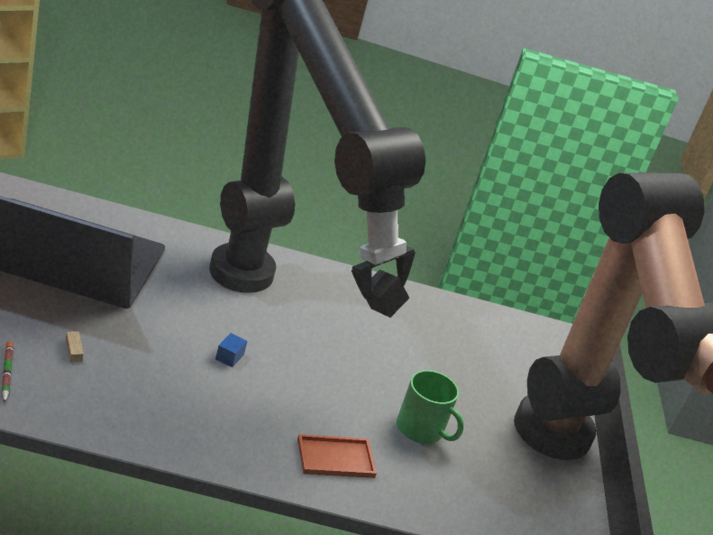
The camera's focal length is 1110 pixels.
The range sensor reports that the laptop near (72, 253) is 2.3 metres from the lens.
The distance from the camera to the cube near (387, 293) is 2.16 metres.
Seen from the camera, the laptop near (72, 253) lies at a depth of 2.3 metres.
